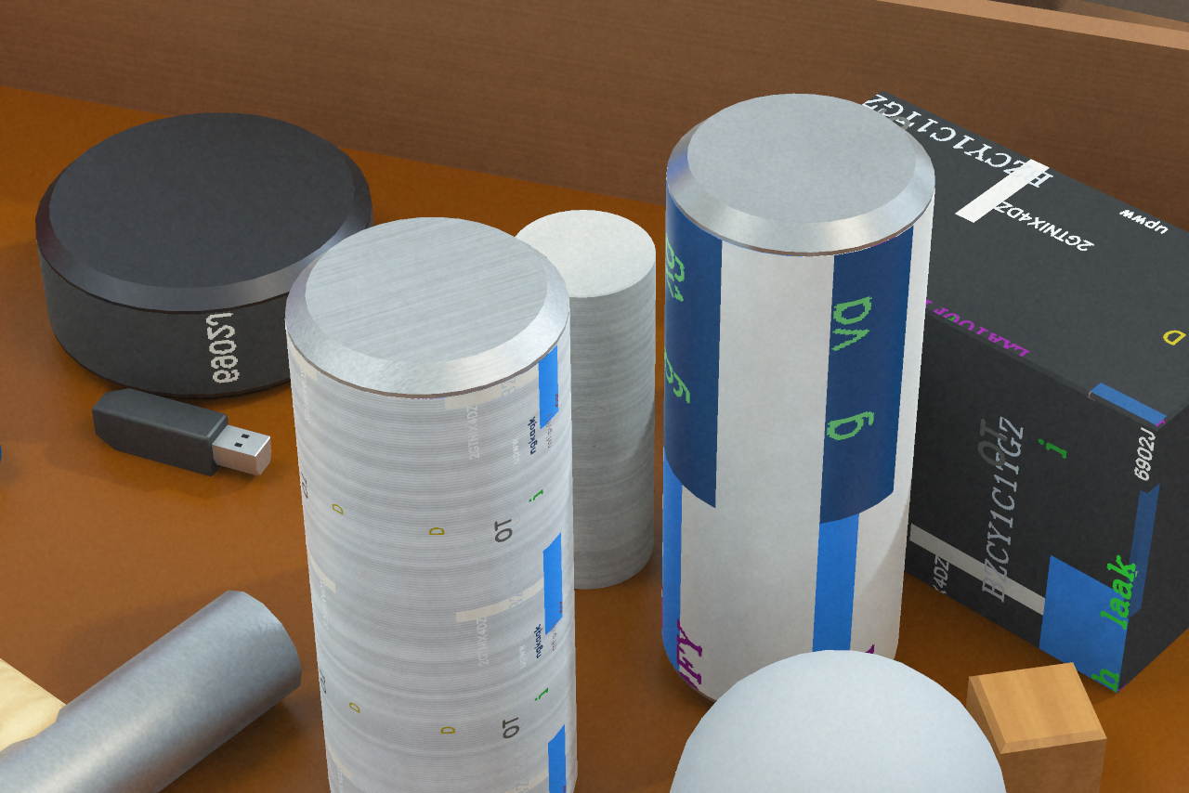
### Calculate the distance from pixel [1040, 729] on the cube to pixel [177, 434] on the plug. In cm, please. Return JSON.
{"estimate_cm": 22.3}

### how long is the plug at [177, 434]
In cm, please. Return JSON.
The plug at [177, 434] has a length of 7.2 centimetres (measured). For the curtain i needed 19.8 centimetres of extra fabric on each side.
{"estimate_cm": 7.2}

